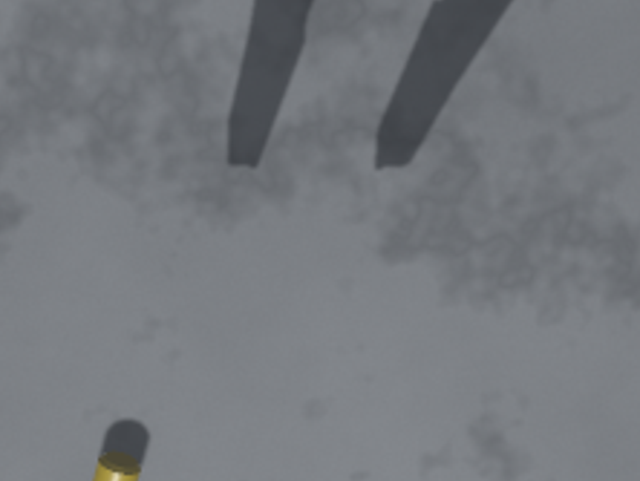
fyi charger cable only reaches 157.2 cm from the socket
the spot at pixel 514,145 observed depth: 21.2 cm.
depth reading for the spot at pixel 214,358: 21.3 cm.
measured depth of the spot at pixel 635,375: 22.6 cm.
